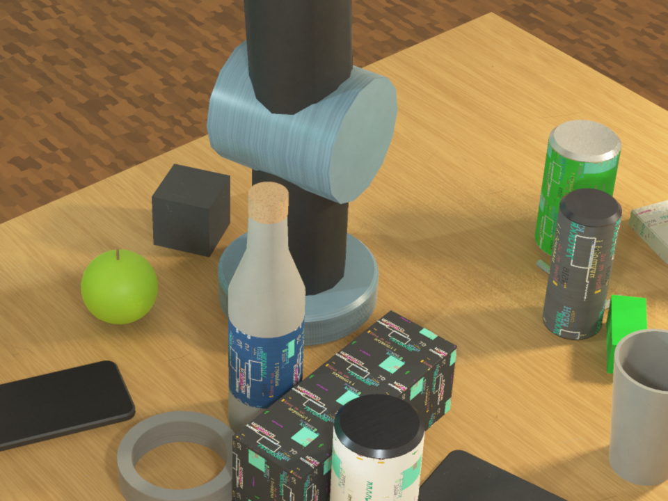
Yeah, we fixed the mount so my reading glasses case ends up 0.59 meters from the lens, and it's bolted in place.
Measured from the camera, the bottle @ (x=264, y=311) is 1.24 meters away.
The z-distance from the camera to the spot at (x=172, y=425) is 1.31 meters.
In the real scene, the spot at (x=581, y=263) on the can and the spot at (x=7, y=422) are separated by 0.5 meters, point to point.
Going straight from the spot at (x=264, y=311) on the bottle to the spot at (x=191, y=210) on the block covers 0.27 meters.
